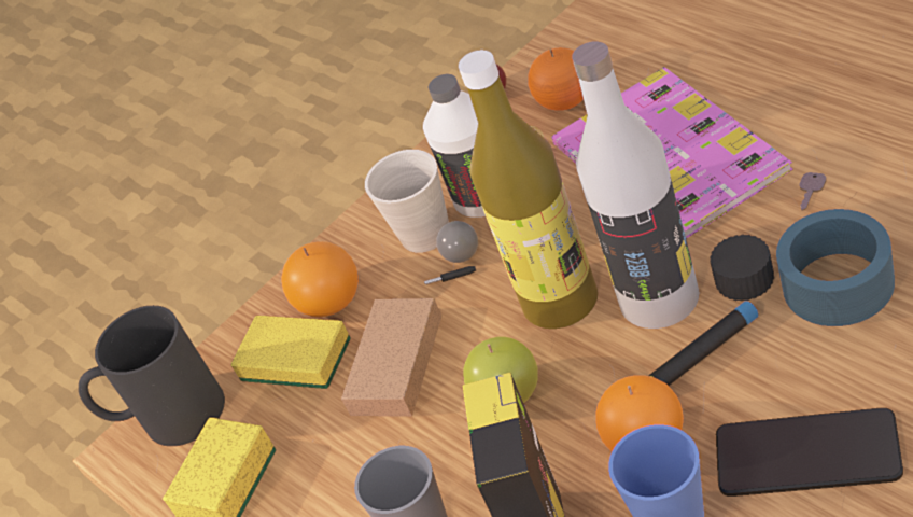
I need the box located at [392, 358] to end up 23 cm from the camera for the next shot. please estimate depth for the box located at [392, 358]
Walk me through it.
True size ≈ 7.0 cm
Edge pixels: (359, 347), (426, 367)
Size in the image = sqrt((426 - 359)^2 + (367 - 347)^2) = 70 px
Focal length ≈ 1450 px
Distance from the camera = focal length * true size / size in the image = 1450 * 7.0 / 70 = 145.0 cm
